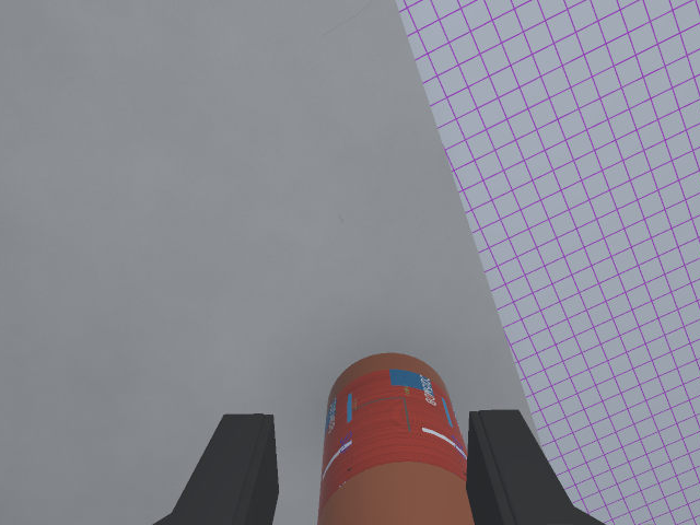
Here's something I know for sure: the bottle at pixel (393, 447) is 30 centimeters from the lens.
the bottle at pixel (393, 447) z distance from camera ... 30 centimeters
